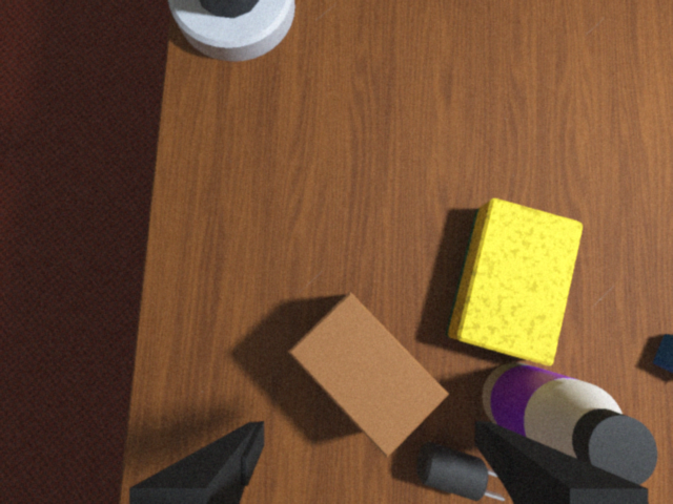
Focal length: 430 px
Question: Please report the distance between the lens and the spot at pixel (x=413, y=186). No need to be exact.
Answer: 31 cm.

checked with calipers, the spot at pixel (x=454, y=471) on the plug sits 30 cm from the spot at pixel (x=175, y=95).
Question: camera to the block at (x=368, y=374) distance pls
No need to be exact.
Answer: 22 cm.

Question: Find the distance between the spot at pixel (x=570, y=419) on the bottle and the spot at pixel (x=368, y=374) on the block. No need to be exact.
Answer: 9 cm.

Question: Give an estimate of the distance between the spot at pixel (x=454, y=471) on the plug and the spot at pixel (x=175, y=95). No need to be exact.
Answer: 30 cm.

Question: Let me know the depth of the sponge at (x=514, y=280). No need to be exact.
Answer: 25 cm.

